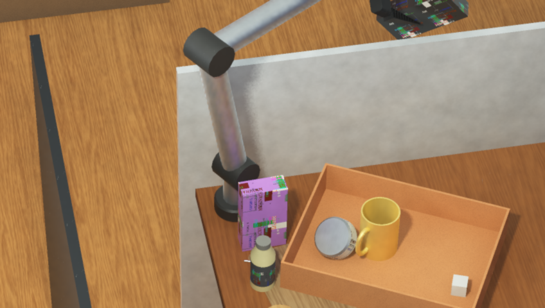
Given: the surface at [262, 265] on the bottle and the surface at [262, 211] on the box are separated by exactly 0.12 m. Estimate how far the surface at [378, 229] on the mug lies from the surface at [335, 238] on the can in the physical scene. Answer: 0.09 m
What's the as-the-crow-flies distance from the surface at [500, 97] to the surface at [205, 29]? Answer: 0.87 m
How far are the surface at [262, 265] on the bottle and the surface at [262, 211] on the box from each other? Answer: 0.12 m
